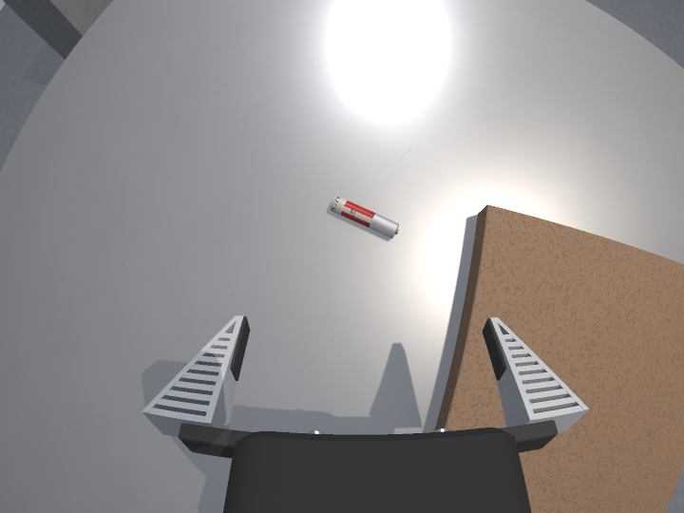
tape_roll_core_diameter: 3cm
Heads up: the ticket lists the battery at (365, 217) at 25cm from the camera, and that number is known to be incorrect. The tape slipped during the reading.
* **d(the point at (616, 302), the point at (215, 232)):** 28cm.
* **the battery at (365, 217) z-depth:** 22cm.
